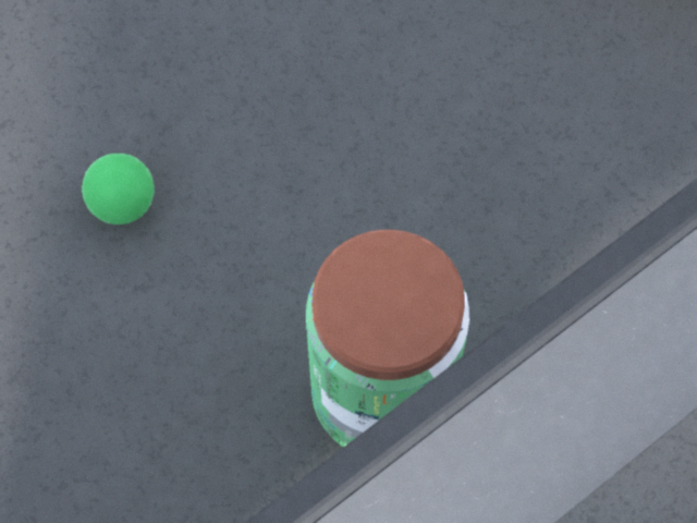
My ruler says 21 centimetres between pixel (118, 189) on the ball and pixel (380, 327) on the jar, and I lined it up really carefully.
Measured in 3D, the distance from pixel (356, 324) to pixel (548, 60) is 28.3 centimetres.
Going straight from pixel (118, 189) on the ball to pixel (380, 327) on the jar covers 21 centimetres.
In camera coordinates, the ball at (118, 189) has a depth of 87 centimetres.
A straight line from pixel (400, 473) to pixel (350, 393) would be 36.7 centimetres long.
